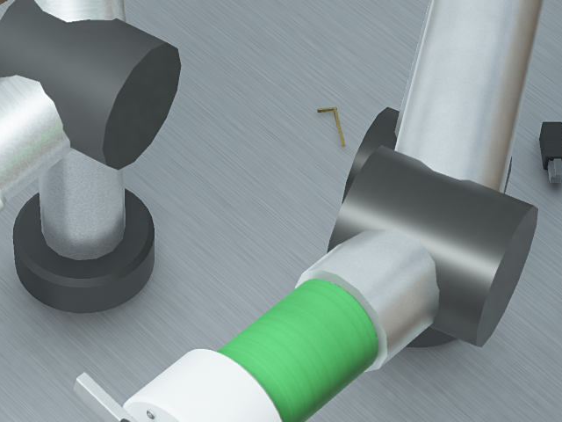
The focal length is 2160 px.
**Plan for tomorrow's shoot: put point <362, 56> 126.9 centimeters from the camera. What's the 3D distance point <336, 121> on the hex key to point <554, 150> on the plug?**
My estimate is 15.4 centimeters.

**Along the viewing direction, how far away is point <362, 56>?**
Depth: 156.9 centimeters.

